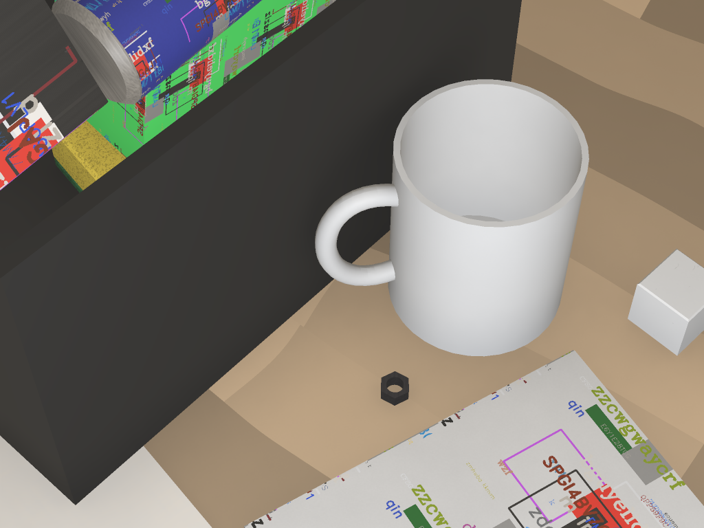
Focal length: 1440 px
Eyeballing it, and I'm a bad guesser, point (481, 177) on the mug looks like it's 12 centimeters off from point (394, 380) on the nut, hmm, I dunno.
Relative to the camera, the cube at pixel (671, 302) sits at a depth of 66 centimeters.
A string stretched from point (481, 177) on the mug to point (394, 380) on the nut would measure 11 centimeters.
